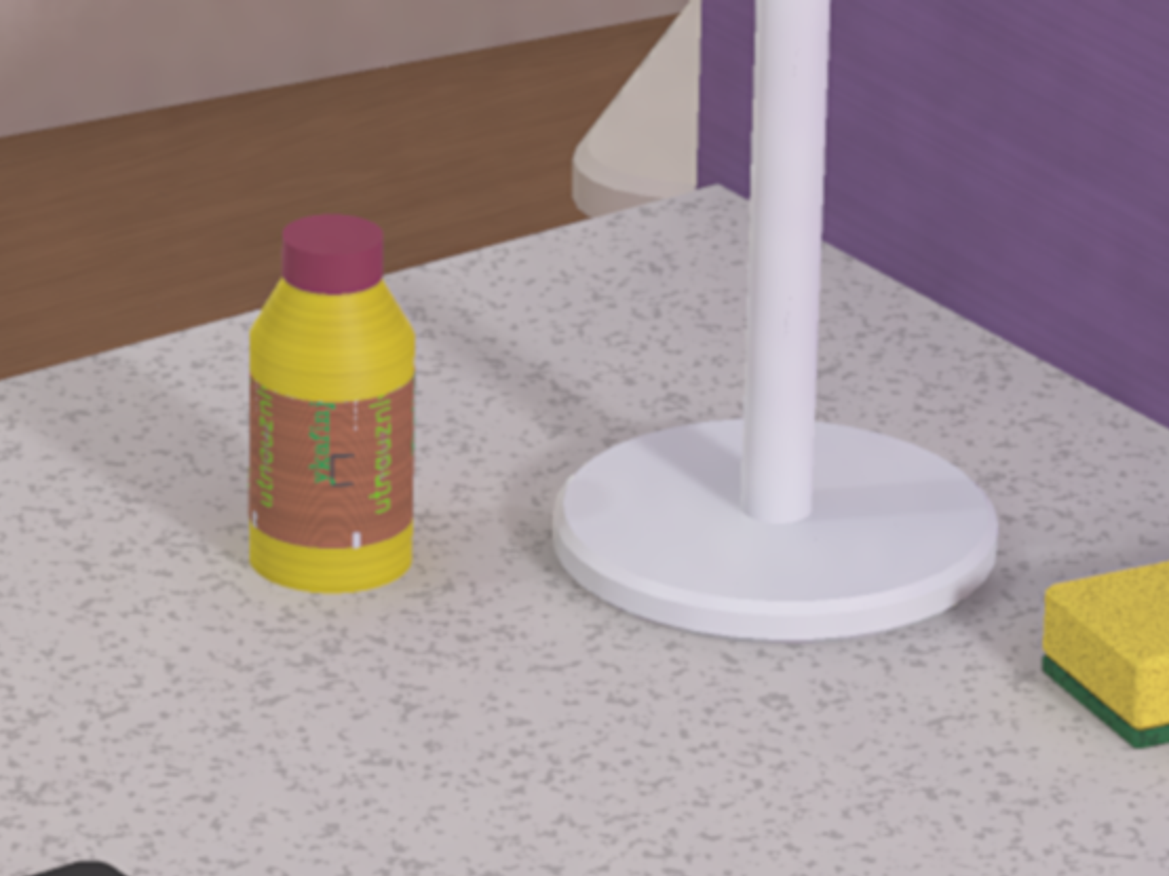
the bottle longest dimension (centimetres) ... 11
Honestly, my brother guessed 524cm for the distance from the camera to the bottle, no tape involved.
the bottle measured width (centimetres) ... 5
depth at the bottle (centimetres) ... 242
